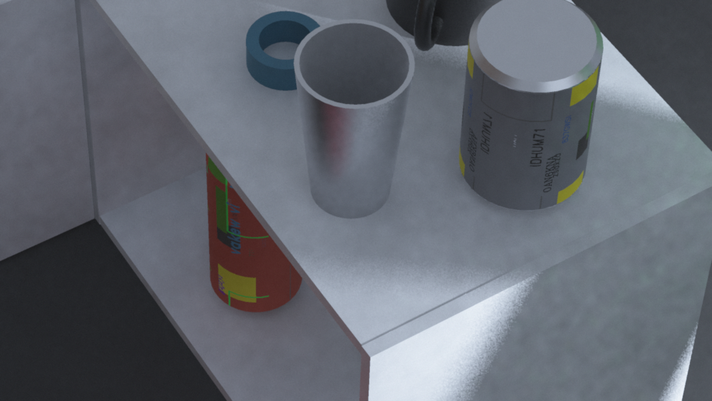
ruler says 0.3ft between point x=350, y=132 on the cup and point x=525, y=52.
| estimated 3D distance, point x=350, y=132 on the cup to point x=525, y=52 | 0.3ft |
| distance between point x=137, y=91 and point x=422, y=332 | 1ft |
